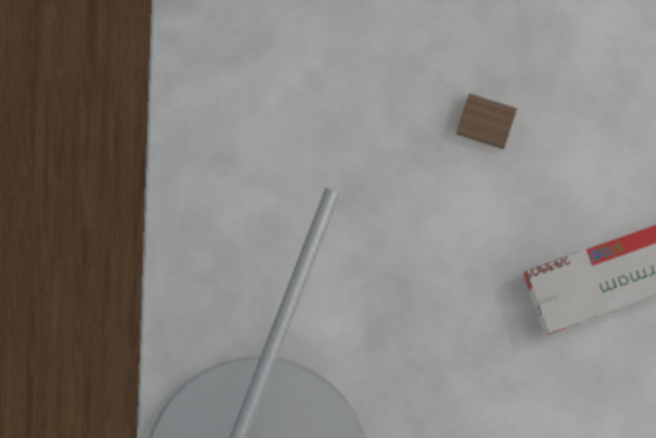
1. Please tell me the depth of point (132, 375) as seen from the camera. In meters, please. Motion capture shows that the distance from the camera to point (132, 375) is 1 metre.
1
